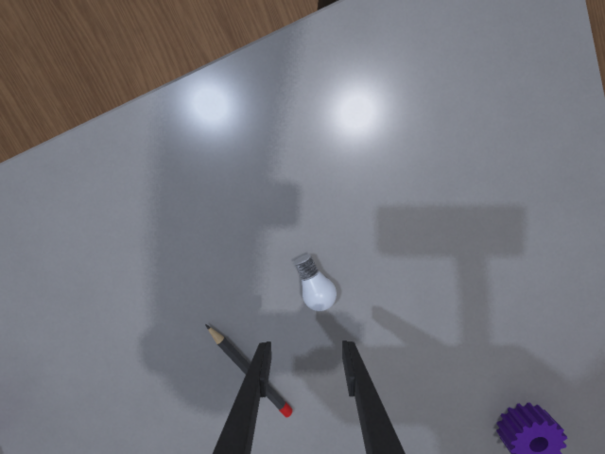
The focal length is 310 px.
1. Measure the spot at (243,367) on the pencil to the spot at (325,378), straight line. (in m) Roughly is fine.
0.06
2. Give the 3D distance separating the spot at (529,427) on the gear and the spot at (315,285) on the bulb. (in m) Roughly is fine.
0.18
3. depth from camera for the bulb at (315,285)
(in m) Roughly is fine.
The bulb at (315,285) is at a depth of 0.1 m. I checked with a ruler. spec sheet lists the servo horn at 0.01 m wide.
0.1
